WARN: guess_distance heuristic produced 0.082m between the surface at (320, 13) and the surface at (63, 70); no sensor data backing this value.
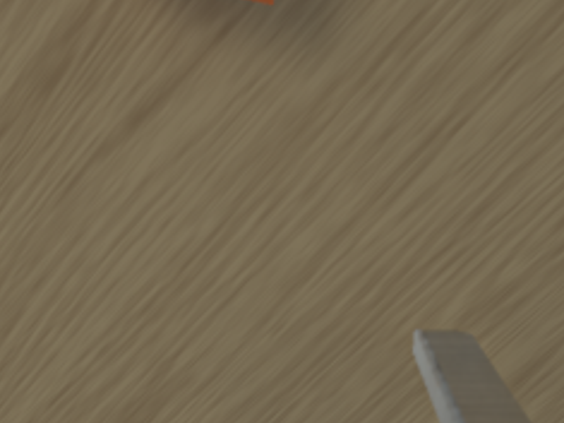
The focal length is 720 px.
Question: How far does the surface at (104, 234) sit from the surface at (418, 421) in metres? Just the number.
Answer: 0.112

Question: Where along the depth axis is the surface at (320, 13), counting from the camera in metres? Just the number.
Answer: 0.171

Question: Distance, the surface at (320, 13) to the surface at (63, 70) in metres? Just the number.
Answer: 0.064

